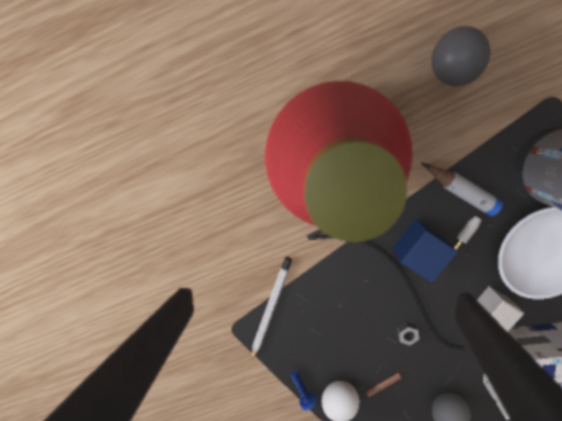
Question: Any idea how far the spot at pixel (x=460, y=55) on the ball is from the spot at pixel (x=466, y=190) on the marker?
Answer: Around 11.3 cm.

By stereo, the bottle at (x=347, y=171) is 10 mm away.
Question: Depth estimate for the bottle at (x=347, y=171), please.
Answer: About 10 cm, going by the photo. Is 10 mm a typo?

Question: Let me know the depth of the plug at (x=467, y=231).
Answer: 31.6 cm or so.

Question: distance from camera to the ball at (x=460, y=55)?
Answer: I'd say 24.8 cm.

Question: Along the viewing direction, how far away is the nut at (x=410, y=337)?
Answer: It's 35.9 cm away.

